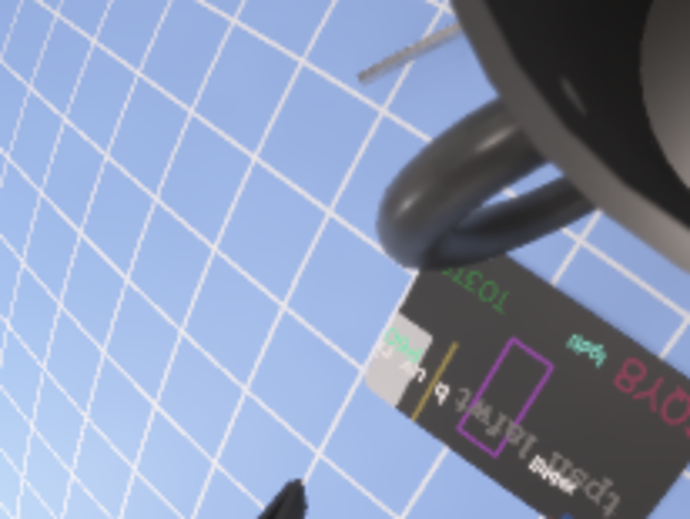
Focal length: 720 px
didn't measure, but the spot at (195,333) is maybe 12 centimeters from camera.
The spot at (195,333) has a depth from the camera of 24 centimeters.
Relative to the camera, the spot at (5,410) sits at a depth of 31 centimeters.
